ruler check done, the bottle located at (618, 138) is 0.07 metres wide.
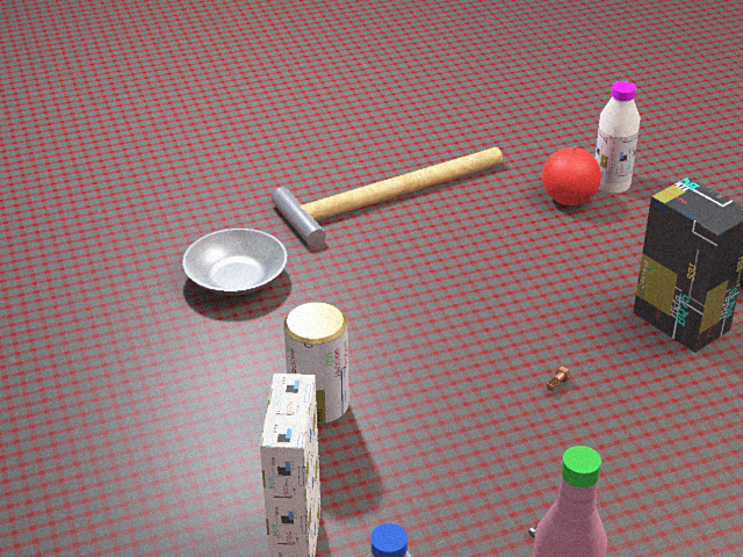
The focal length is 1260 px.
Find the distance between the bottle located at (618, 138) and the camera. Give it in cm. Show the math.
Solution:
Physical size = 7.0 cm (as stated)
Endpoints: (597, 134), (637, 139)
Size in the image = √((637 − 597)² + (139 − 134)²) = 40 px
Distance = focal length × physical size ÷ size in the image = 1260 × 7.0 ÷ 40 = 220.5 cm
